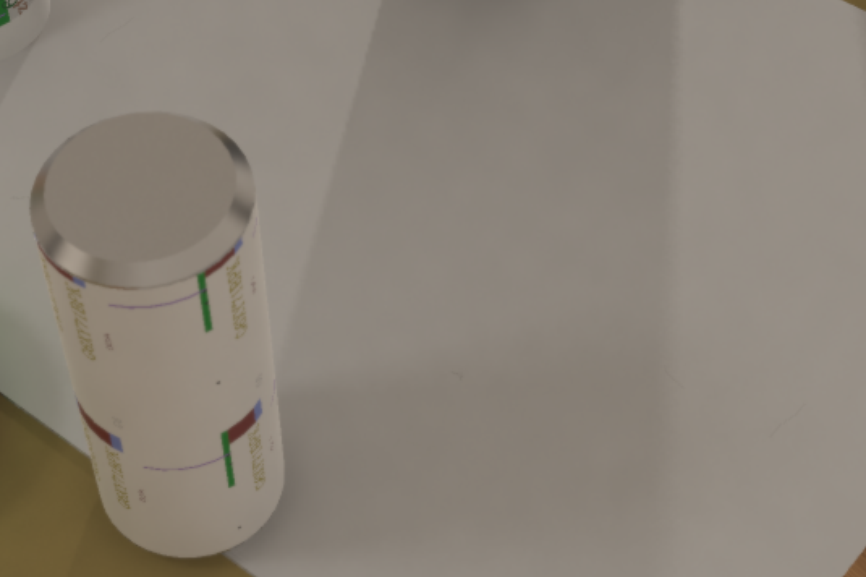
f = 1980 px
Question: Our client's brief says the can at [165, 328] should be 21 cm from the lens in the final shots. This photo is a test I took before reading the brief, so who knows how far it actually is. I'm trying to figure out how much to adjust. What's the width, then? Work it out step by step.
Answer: Distance ≈ 48.6 cm
Edges: (67, 360), (268, 309)
Apparent span = √((268 - 67)² + (360 - 309)²) = 207 px
Real span = distance · apparent span / focal length = 48.6 · 207 / 1980 = 5.1 cm
